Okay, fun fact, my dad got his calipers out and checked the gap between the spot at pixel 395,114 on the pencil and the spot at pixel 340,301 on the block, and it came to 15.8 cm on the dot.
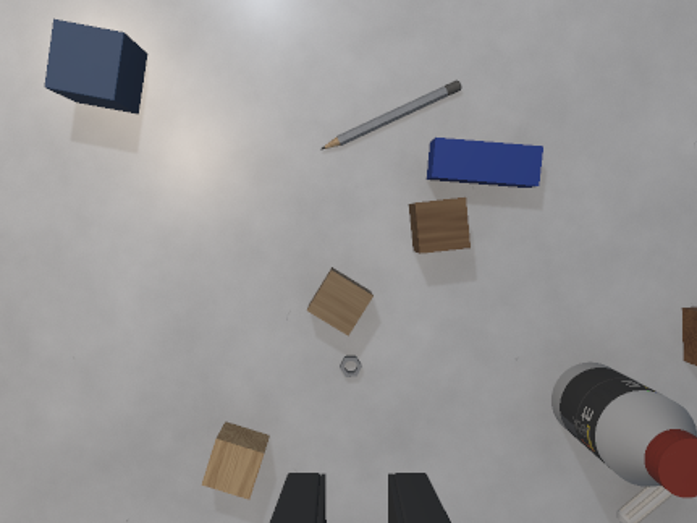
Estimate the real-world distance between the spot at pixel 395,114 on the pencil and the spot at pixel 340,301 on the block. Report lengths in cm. 15.8 cm
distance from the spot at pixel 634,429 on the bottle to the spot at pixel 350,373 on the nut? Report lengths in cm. 21.5 cm
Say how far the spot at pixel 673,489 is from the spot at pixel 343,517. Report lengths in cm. 26.4 cm
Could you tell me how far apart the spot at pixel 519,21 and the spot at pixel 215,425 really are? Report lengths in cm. 42 cm
